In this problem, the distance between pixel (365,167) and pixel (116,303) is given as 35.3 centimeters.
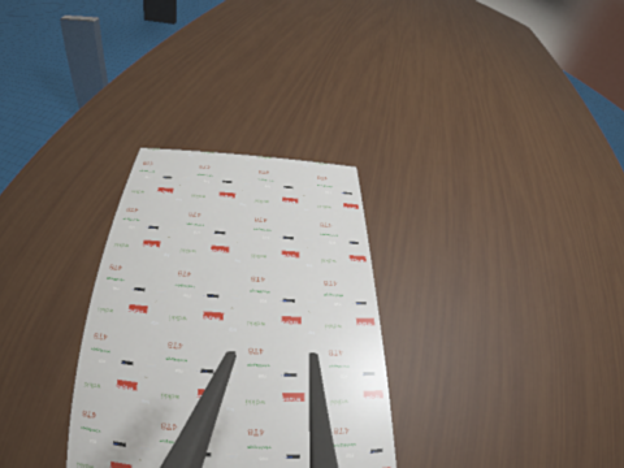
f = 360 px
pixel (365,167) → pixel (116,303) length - 35.3 centimeters.
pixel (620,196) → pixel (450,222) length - 59.8 centimeters.
